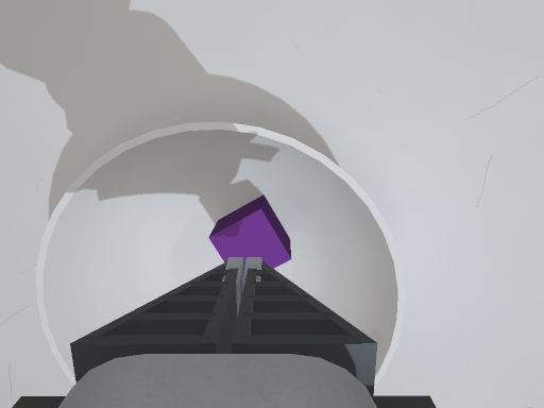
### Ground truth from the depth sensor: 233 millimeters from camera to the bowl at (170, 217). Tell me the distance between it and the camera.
233 millimeters

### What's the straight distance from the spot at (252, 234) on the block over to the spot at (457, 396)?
Approximately 187 millimeters

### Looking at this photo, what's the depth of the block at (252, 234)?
Approximately 201 millimeters

